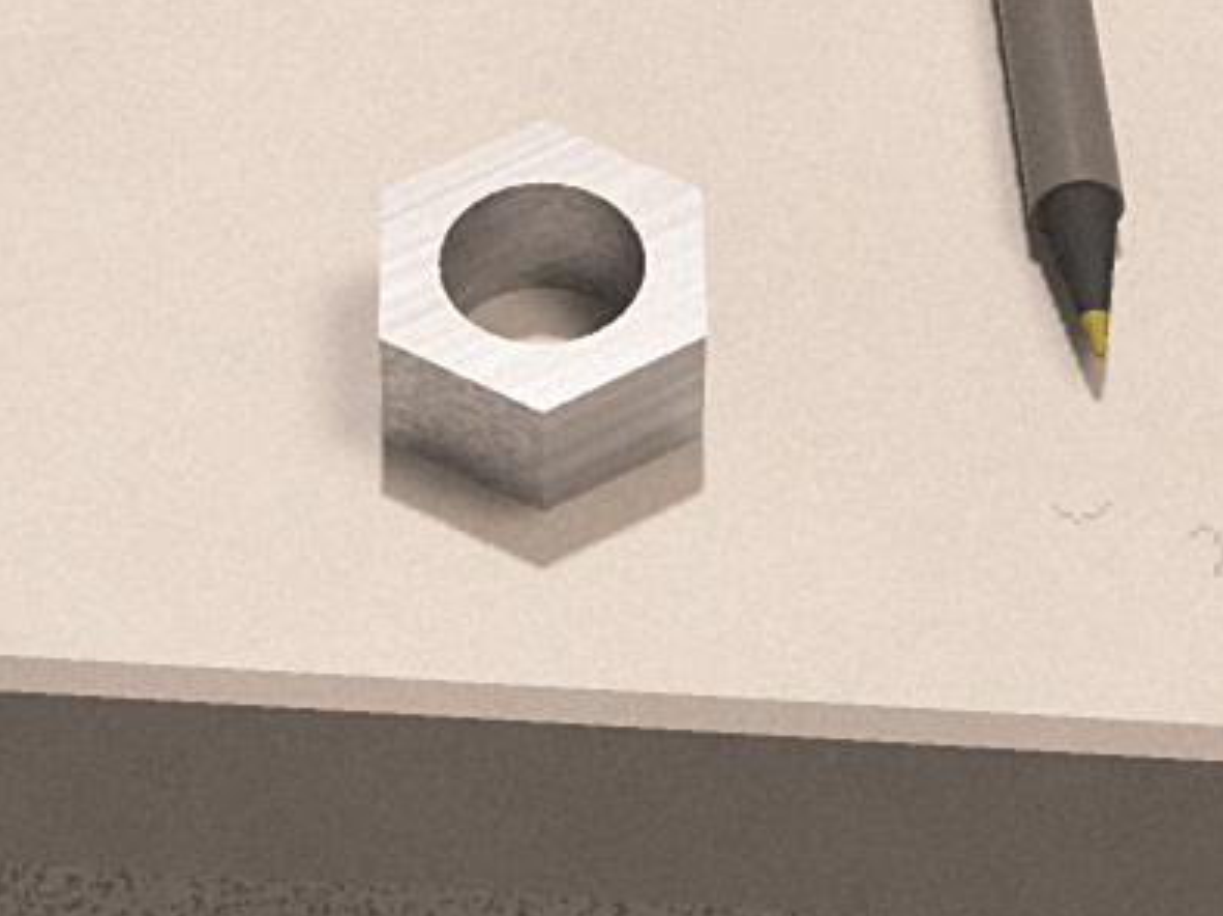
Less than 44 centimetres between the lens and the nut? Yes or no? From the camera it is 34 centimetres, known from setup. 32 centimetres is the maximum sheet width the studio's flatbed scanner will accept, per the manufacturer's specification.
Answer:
Yes.
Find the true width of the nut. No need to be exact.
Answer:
Around 2 centimetres.
